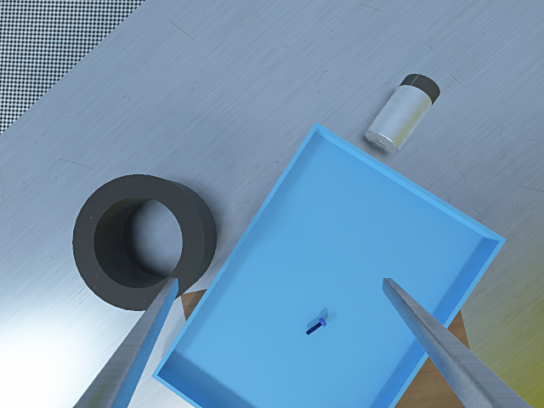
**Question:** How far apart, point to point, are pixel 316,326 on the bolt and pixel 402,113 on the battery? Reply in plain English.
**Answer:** That's roughly 20.1 cm.

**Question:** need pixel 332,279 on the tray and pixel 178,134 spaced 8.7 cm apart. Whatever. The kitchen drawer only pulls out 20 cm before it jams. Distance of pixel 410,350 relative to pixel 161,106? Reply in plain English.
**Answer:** Looks like 33.1 cm.

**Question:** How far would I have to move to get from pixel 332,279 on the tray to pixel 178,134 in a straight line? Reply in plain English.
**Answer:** approx 20.4 cm

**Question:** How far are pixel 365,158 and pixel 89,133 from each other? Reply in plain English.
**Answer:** I'd say 27 cm.

